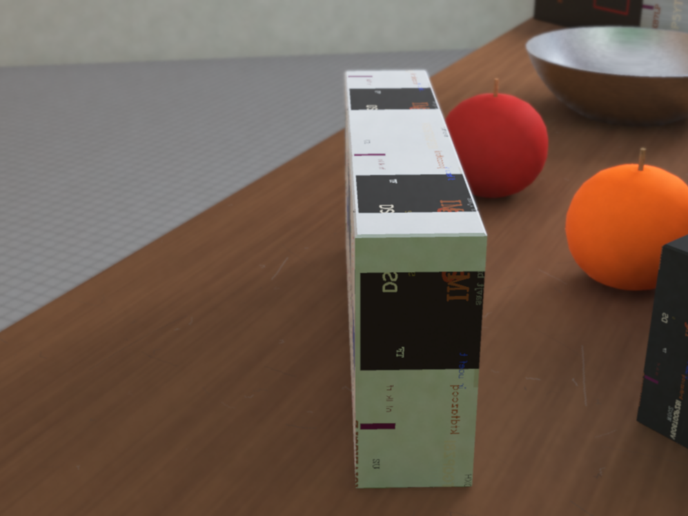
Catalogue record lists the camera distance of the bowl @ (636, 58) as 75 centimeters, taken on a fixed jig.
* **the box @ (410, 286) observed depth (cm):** 29
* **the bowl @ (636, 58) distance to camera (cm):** 75
